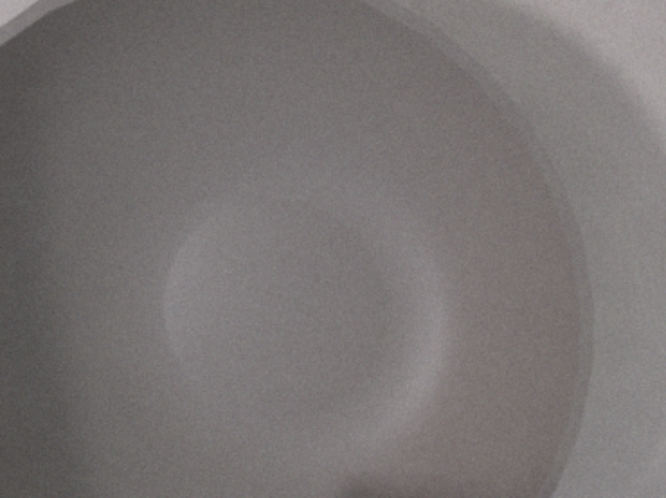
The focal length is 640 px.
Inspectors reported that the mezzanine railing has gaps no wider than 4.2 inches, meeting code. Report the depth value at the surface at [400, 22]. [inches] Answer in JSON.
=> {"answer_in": 5.2}
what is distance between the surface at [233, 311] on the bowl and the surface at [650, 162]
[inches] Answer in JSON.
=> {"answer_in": 4.8}
